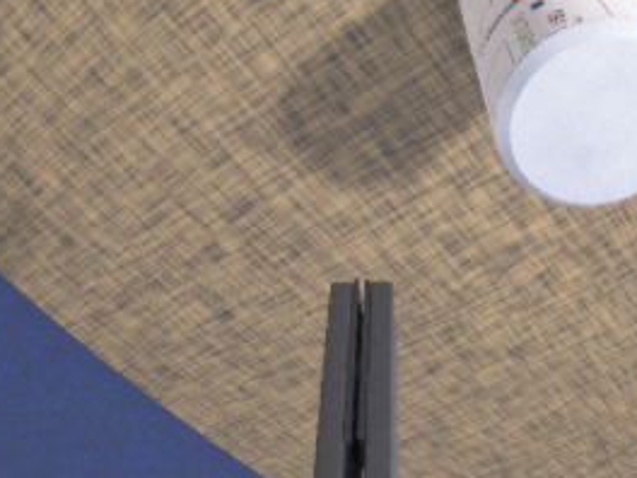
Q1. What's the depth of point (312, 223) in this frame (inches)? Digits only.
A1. 15.3

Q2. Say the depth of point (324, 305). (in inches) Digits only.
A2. 16.8

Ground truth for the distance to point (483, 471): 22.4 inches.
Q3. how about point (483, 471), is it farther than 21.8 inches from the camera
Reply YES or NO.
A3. YES

